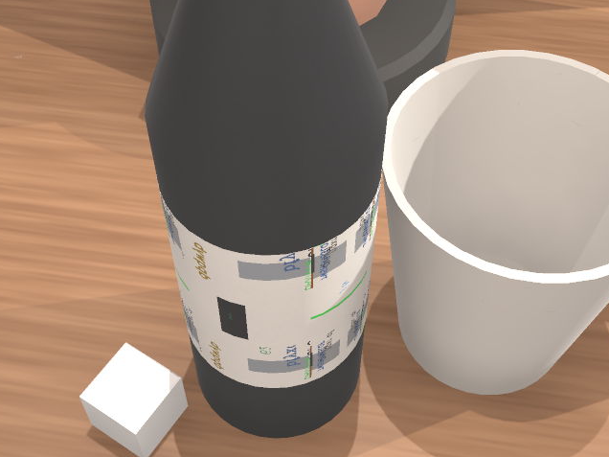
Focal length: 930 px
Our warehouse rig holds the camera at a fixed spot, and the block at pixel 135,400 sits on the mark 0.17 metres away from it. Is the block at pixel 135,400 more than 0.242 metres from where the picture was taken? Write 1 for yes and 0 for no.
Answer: 0
